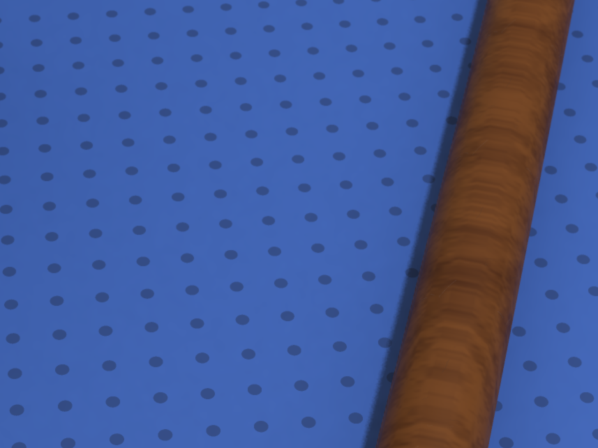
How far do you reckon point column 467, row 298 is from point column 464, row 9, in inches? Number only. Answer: 5.8
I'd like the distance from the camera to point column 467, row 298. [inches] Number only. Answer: 16.8
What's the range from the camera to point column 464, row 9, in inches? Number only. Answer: 21.5
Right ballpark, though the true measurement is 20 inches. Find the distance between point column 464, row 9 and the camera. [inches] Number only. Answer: 20
